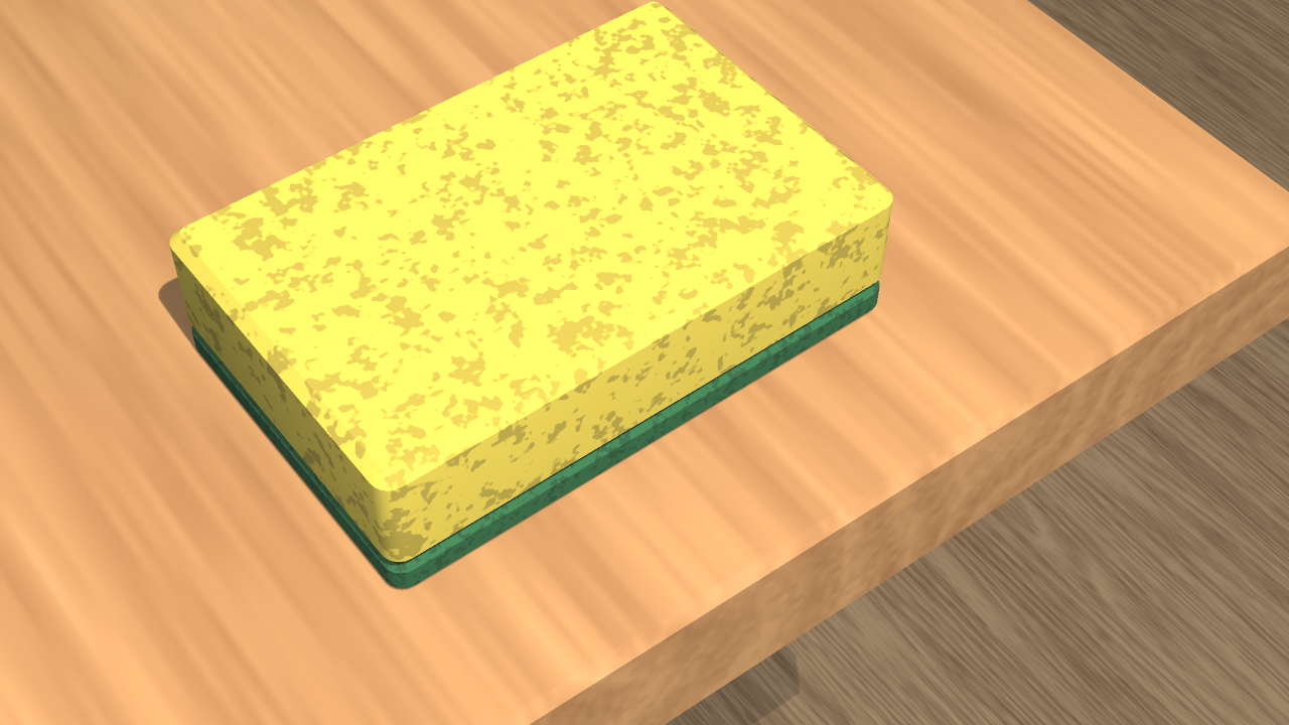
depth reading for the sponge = 29.5 centimeters
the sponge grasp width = 6.9 centimeters
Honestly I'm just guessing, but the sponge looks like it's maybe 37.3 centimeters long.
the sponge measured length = 10.3 centimeters
